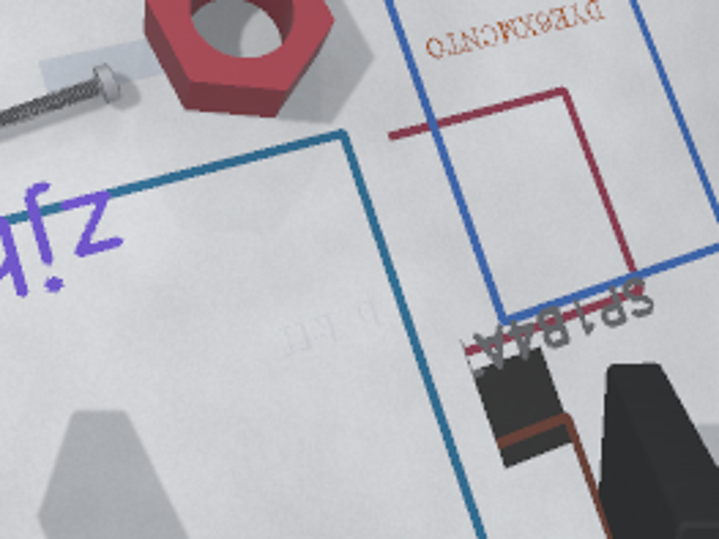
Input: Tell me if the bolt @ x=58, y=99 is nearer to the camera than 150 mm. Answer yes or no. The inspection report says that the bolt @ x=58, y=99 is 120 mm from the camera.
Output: Yes
